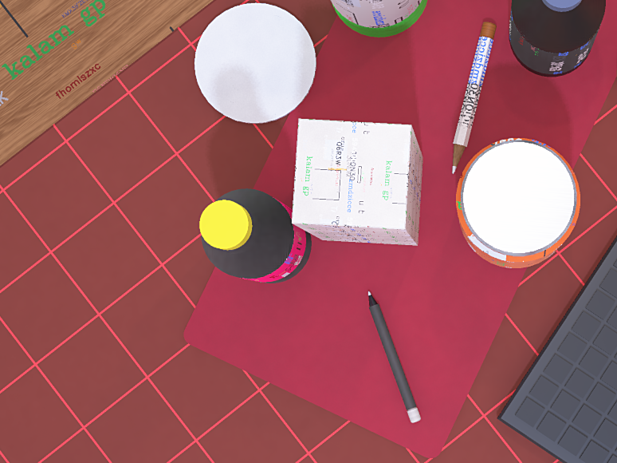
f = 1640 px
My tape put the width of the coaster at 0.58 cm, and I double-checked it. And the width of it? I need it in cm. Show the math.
0.58 cm can't be right, so I'll go by the picture.
Depth ≈ 124.7 cm
Opposite edges: (212, 106), (297, 20)
Apparent span = √((297 − 212)² + (106 − 20)²) = 121 px
Real span = depth × apparent span / focal length = 124.7 × 121 / 1640 = 9.2 cm
